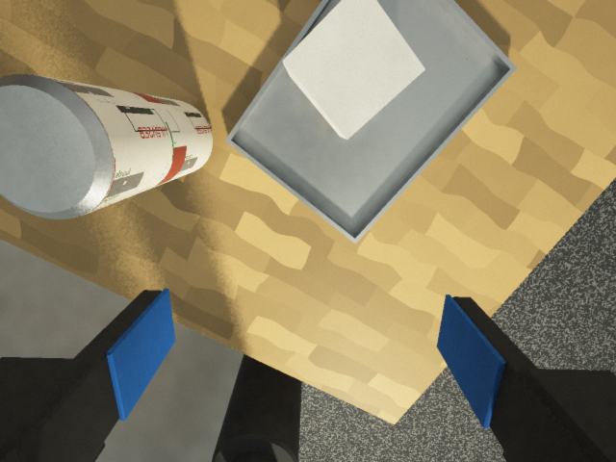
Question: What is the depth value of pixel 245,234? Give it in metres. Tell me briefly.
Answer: It's roughly 0.266 m from the lens.

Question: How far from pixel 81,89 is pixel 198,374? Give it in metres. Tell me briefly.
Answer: roughly 0.573 m

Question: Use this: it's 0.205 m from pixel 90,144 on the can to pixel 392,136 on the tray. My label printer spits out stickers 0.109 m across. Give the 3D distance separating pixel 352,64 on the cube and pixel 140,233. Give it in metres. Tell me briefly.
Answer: It comes to 0.228 m.

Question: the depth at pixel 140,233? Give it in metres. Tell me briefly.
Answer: 0.287 m.

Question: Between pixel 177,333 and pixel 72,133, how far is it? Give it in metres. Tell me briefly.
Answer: 0.651 m

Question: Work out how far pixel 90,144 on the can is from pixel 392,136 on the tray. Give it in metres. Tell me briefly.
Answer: Straight line: 0.205 m.

